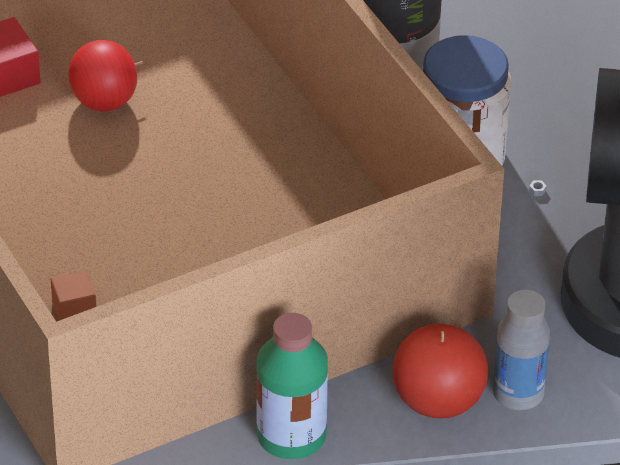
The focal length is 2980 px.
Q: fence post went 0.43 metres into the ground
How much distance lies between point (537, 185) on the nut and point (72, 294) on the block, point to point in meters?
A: 0.43
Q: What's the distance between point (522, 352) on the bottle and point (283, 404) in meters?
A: 0.2
